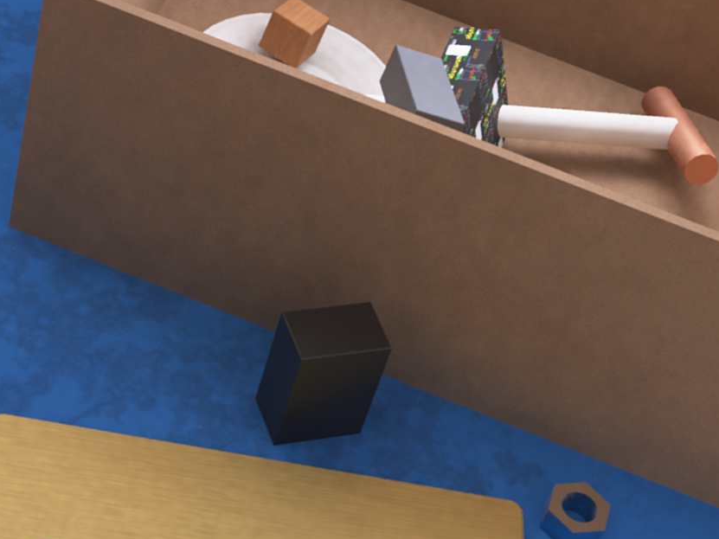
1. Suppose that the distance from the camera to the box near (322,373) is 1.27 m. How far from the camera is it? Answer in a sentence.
The depth of the box near (322,373) is 1.27 m.
